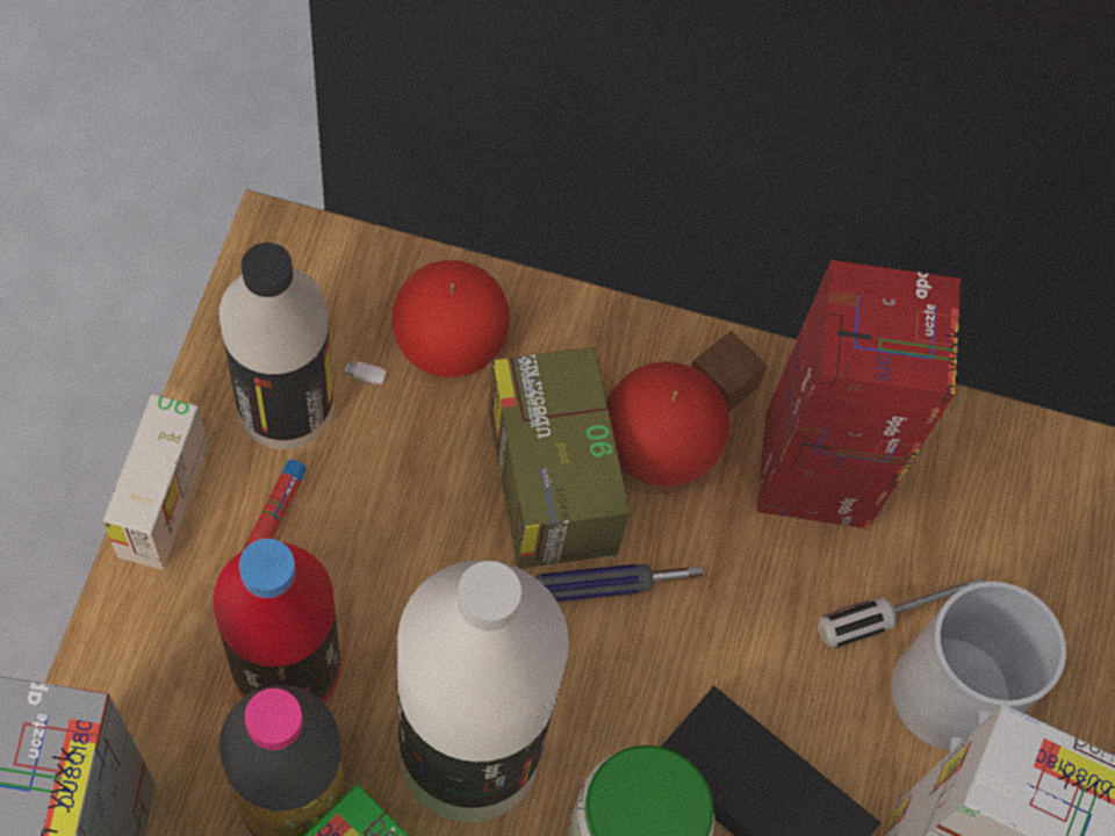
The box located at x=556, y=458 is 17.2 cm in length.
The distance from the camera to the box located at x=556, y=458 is 148.9 cm.
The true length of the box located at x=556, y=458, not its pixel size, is 17.2 cm.
